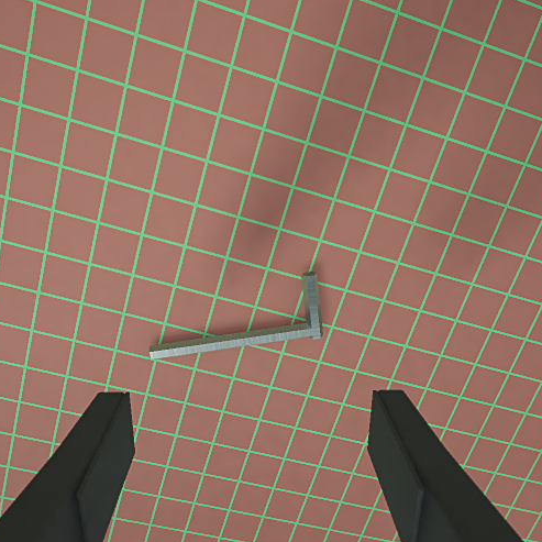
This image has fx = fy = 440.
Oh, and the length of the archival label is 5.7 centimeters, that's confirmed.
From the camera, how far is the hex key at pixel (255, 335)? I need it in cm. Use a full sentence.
The depth of the hex key at pixel (255, 335) is 16 centimeters.
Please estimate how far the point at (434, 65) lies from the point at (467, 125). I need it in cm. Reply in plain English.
Straight-line distance, the point at (434, 65) to the point at (467, 125): 2 centimeters.
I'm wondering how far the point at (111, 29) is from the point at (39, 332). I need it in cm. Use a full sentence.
A straight line from the point at (39, 332) to the point at (111, 29) would be 11 centimeters long.
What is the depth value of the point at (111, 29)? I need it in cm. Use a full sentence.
The distance between the lens and the point at (111, 29) is 14 centimeters.
